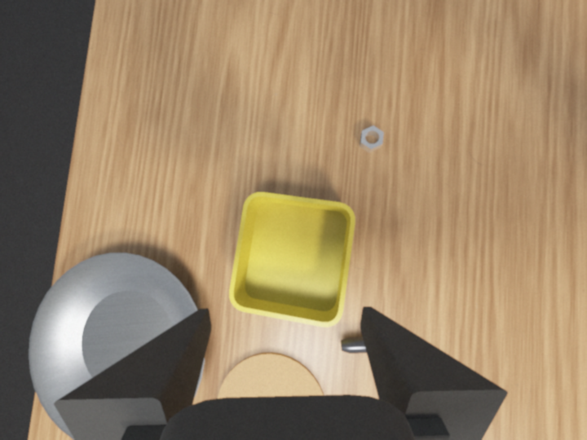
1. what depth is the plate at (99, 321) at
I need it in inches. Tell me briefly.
I'd say 10 inches.
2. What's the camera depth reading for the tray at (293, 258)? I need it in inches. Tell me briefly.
Around 9.4 inches.
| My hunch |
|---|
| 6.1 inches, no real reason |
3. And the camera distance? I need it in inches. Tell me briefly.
It's roughly 9.4 inches from the lens.
